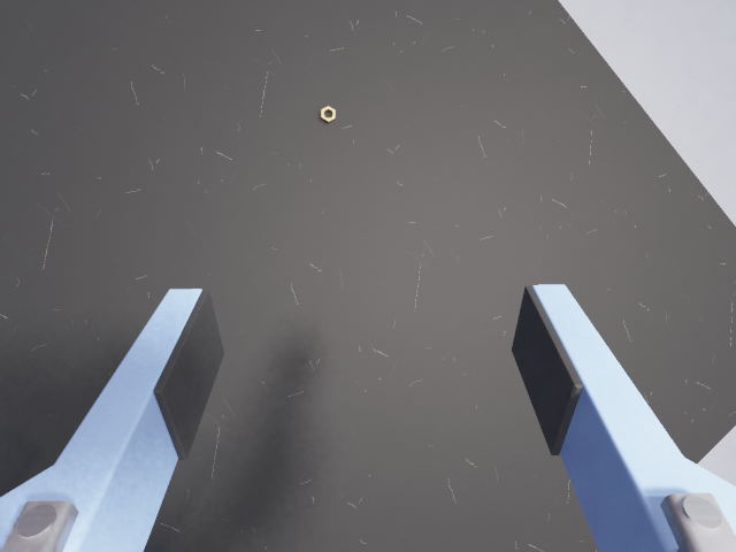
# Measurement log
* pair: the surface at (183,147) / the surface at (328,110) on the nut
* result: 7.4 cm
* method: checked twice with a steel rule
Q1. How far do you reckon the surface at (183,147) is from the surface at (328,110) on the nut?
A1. Straight line: 7.4 cm.

